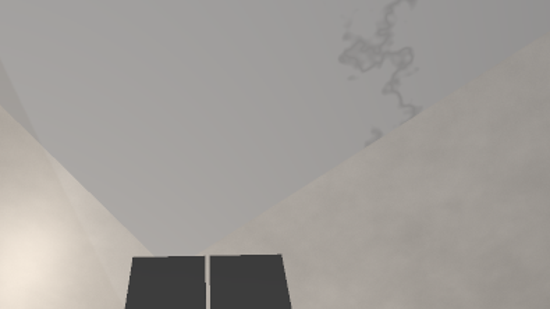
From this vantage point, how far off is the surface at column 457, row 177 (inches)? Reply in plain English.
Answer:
Depth: 18.3 inches.
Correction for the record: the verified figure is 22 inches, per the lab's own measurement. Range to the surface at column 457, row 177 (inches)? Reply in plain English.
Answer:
22 inches from the camera.
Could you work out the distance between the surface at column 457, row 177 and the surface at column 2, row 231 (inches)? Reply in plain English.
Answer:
Straight line: 15.9 inches.
